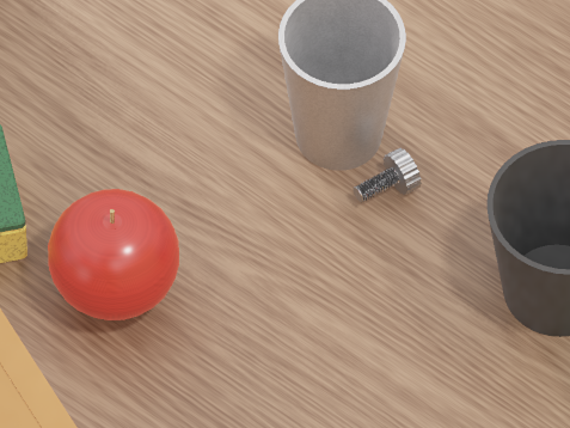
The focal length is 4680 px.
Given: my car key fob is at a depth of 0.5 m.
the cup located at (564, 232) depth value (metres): 2.5
